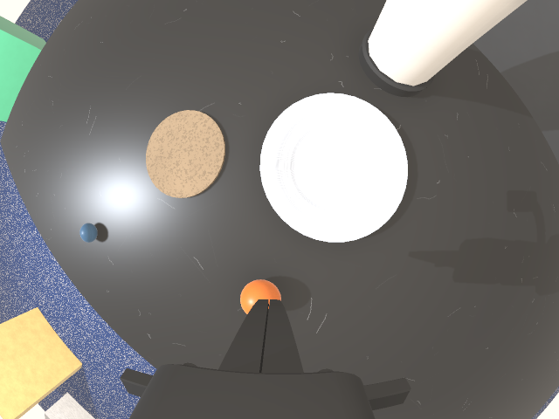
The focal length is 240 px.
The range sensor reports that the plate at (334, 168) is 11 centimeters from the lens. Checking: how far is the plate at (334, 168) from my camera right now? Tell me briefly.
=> 11 centimeters, as you mentioned.
